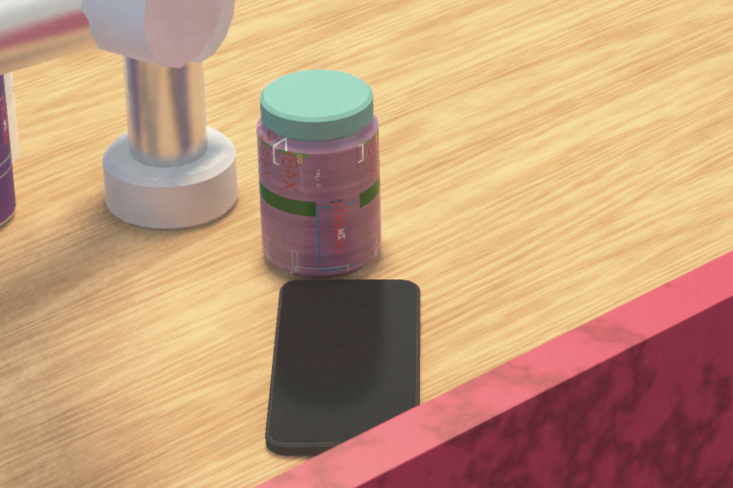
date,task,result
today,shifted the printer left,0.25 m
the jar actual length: 0.12 m
